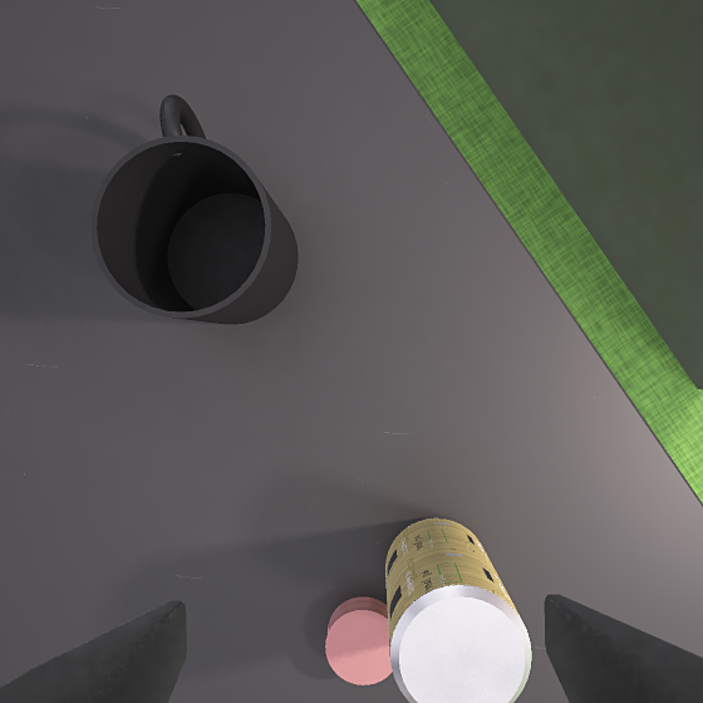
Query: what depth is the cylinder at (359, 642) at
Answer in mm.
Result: 398
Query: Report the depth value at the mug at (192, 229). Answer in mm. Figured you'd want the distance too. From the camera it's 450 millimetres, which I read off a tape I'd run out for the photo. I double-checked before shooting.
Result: 450
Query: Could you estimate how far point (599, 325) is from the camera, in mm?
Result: 1326
